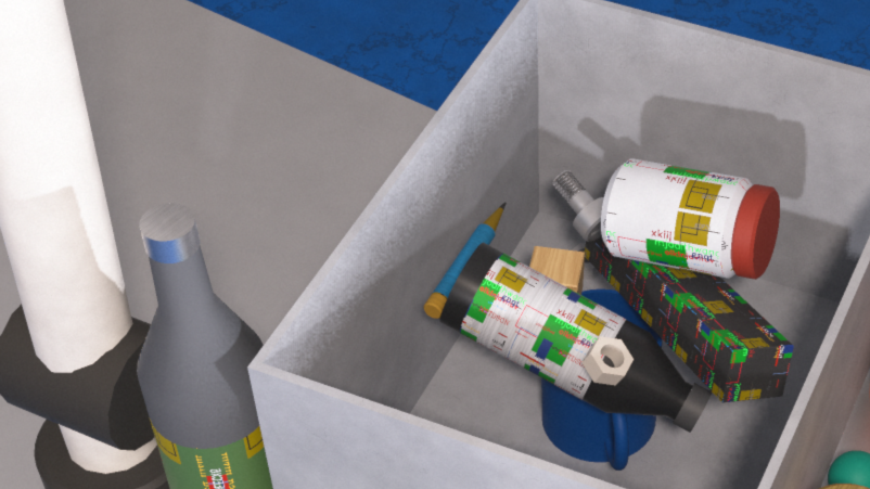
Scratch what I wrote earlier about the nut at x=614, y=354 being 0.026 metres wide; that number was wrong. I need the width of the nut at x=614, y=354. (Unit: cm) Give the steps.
Distance ≈ 101.7 cm
Endpoints: (591, 377), (623, 344)
Size in the image = √((623 − 591)² + (377 − 344)²) = 46 px
Focal length ≈ 1640 px
Real size = distance × size in the image / focal length = 101.7 × 46 / 1640 = 2.9 cm
